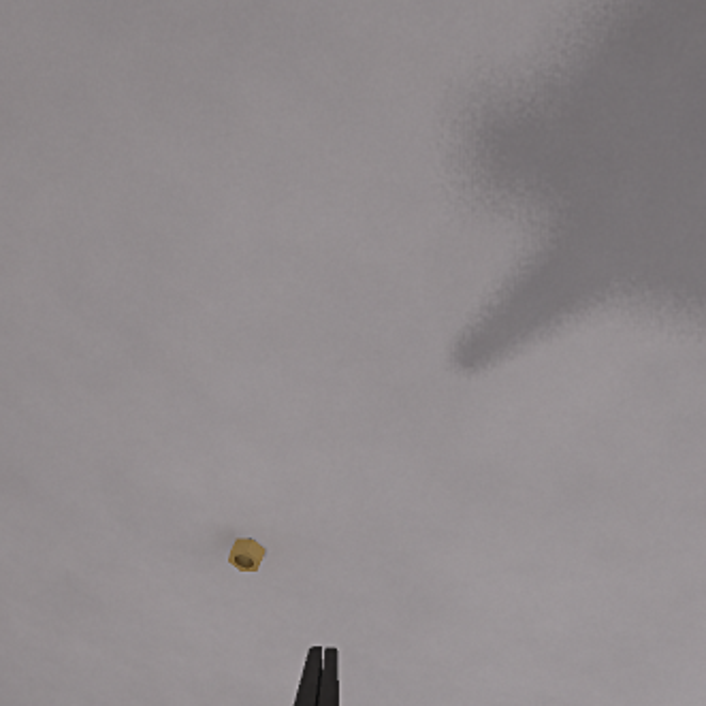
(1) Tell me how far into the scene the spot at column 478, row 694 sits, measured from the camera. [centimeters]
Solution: 33.7
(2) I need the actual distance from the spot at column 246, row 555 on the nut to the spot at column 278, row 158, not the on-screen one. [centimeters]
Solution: 16.3
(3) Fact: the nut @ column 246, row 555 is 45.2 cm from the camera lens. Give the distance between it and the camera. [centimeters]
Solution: 45.2
